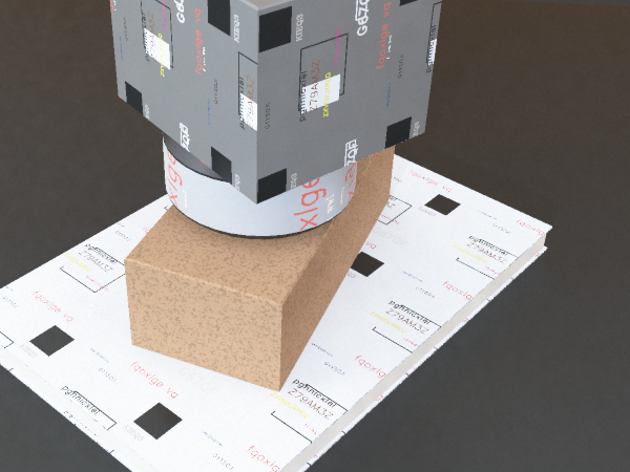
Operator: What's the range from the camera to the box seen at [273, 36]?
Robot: 32.5 centimetres
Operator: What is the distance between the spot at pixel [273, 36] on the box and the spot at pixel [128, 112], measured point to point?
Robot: 30.2 centimetres
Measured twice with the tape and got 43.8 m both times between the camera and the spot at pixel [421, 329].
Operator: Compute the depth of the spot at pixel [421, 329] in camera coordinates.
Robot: It looks closer to 43.8 centimetres, so I'd double-check that 43.8 m.
